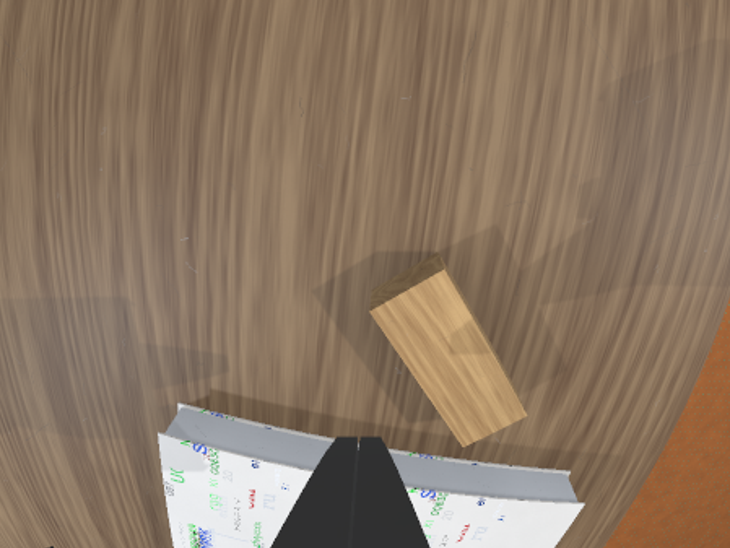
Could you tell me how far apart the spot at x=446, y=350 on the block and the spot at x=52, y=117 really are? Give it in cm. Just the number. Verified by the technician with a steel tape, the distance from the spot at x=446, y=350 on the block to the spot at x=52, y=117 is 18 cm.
18
